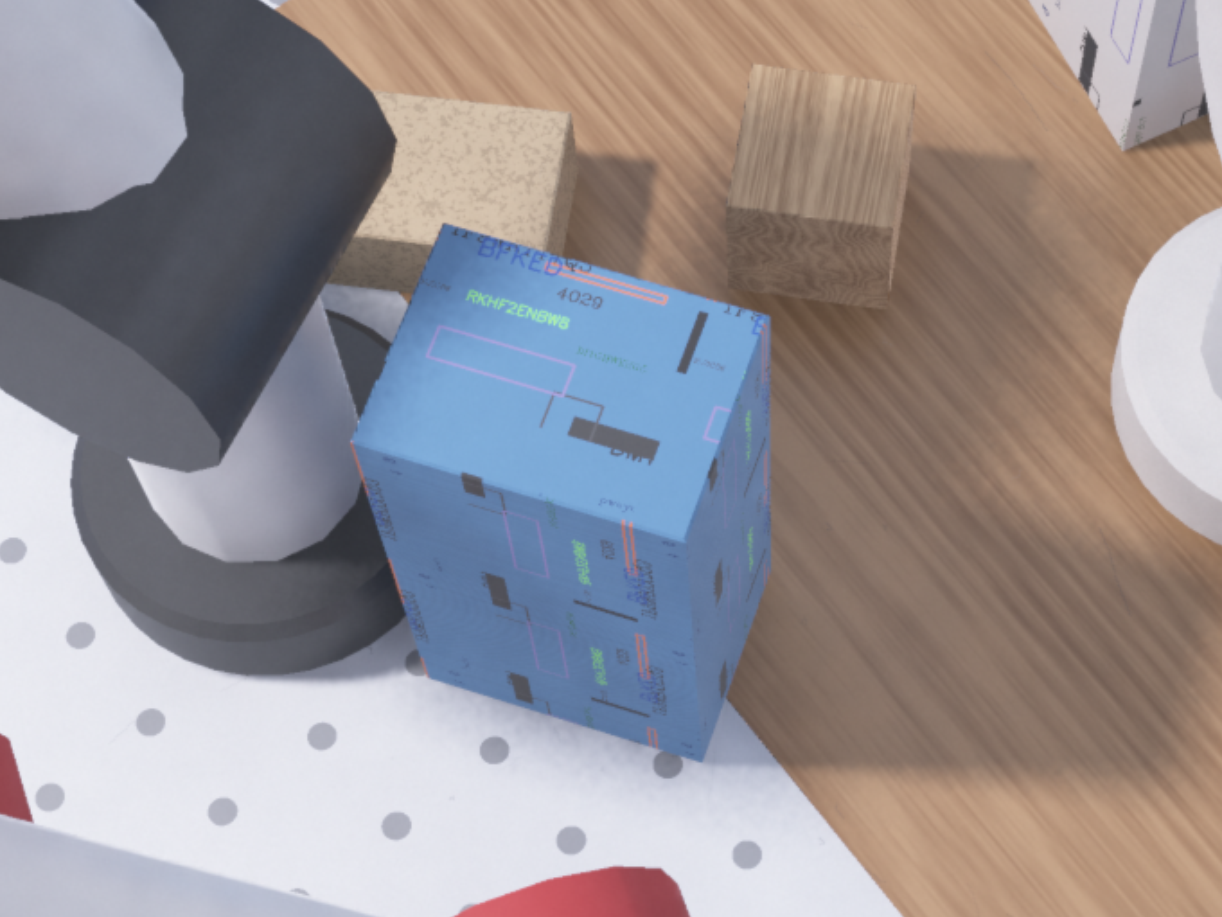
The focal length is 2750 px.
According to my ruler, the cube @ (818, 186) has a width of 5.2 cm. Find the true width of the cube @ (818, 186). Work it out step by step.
Actual size ~ 5.2 cm, as given
No estimate is needed, so the answer is 5.2 cm.
